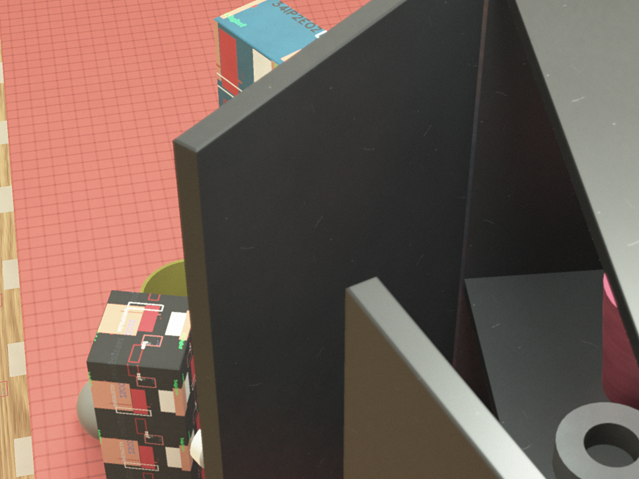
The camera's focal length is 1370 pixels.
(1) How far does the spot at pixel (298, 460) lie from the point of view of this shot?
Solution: Around 81 cm.
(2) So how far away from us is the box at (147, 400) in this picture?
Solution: 92.5 cm.
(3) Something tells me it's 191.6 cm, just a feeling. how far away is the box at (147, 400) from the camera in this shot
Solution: Its depth is about 92.5 cm.
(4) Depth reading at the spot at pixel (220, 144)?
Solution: The spot at pixel (220, 144) sits about 60.5 cm away.
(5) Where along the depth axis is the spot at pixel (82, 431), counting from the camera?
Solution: The camera is 112.5 cm from the spot at pixel (82, 431).
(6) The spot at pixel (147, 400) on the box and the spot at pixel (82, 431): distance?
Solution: About 22 cm, straight-line.
